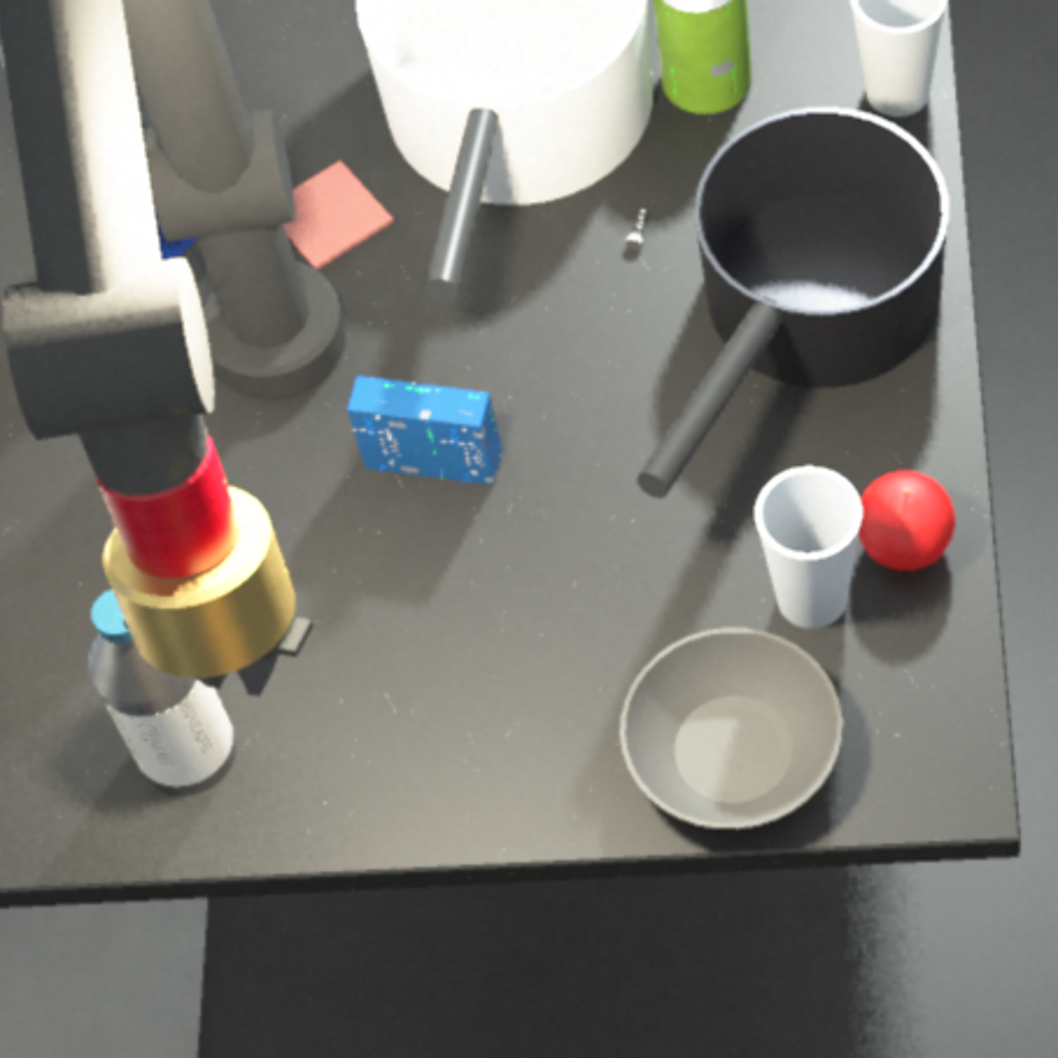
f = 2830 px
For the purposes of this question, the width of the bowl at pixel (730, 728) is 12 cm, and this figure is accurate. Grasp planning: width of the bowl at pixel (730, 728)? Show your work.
Actual span = 12.0 cm, as given
So the width is 12.0 cm.
